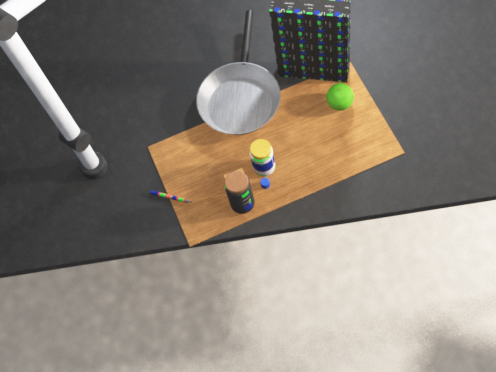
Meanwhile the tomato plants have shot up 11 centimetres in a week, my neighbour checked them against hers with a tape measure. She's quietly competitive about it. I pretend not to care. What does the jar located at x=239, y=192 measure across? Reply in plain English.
Roughly 6 centimetres.
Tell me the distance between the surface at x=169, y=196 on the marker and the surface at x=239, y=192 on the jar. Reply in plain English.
Just about 25 centimetres.
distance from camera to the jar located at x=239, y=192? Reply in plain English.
It's roughly 191 centimetres from the lens.
